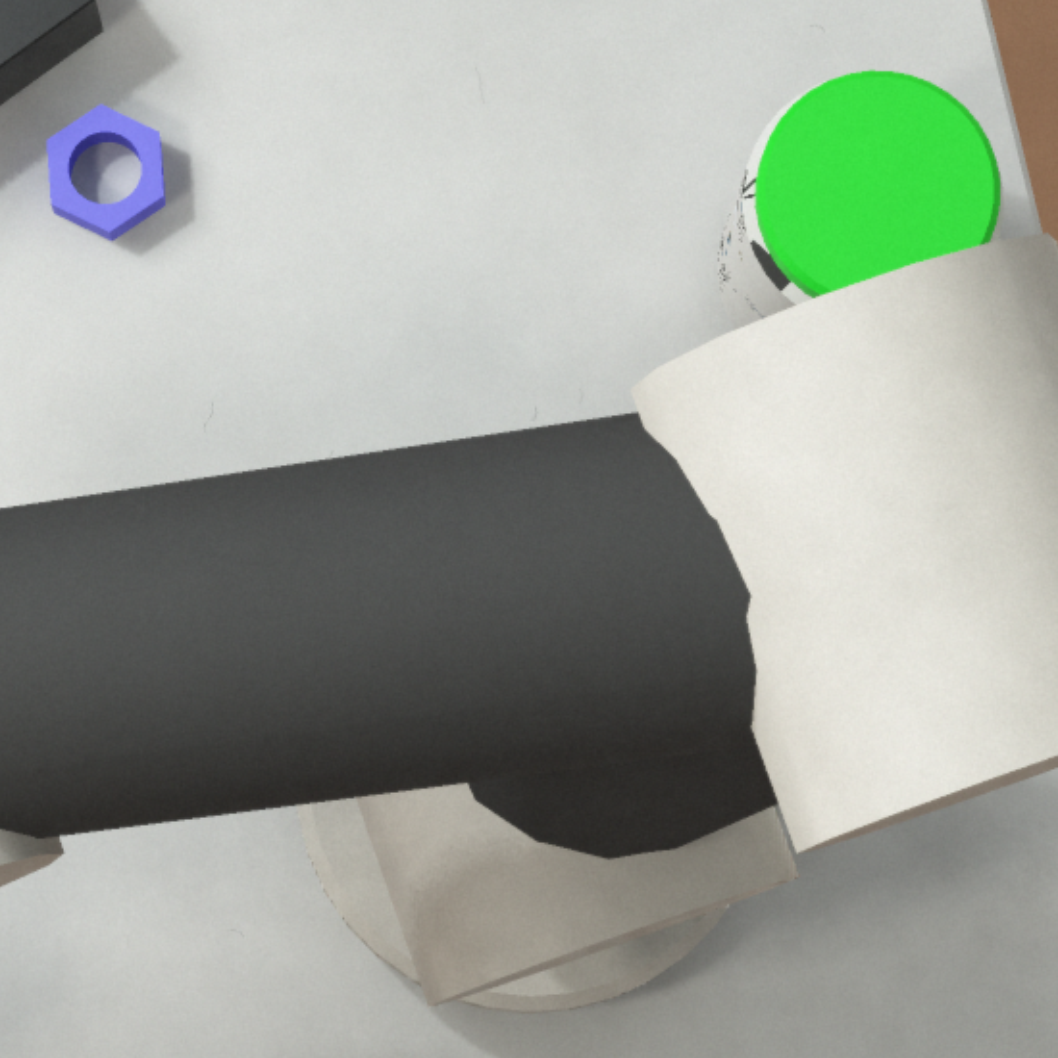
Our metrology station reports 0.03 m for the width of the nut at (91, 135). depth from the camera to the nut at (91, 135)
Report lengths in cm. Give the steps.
Actual size ≈ 3.0 cm (from the question)
Edges: (51, 175), (162, 168)
Apparent size = √((162 - 51)² + (175 - 168)²) = 111 px
Focal length ≈ 5750 px
Depth = focal length × actual size / apparent size = 5750 × 3.0 / 111 = 155.4 cm
